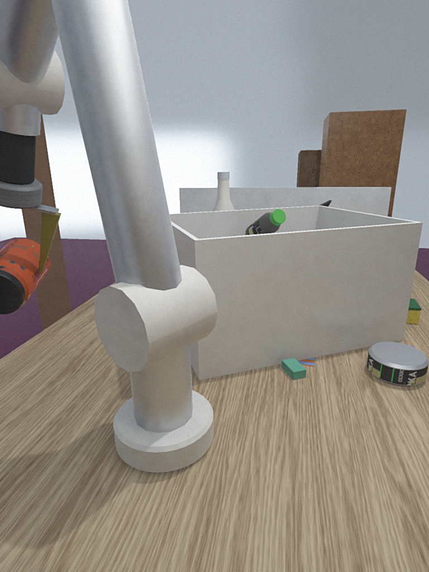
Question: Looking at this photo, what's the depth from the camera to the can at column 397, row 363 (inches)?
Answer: 21.1 inches

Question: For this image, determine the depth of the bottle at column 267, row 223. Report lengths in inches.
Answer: 28.8 inches

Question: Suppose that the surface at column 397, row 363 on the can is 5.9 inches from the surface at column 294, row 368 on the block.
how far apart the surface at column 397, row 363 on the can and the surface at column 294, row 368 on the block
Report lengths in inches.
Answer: 5.9 inches

